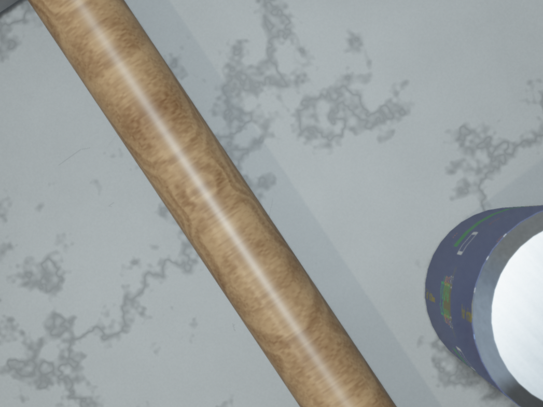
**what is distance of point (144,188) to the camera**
502 mm

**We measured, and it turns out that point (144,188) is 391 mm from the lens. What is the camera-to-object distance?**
391 mm

